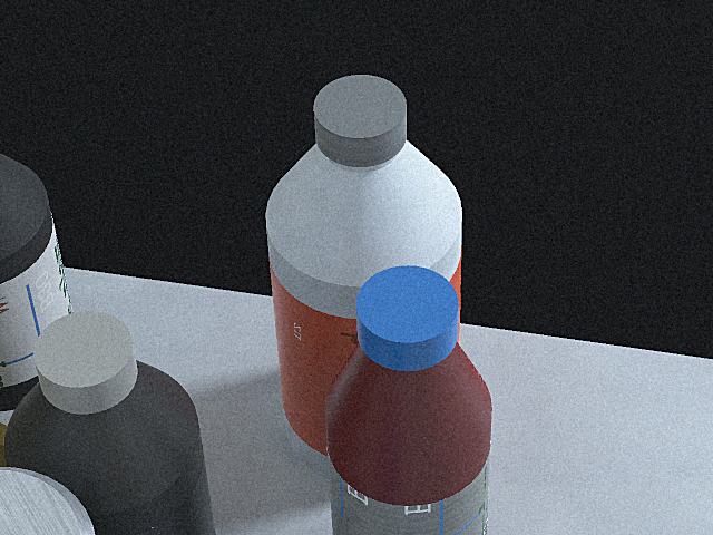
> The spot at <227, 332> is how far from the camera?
74.5 centimetres
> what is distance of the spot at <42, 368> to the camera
55.2 centimetres
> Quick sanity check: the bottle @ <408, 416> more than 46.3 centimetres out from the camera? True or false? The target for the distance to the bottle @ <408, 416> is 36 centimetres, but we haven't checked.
true
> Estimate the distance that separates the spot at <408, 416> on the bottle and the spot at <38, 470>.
11.8 centimetres
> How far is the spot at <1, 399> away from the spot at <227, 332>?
9.4 centimetres
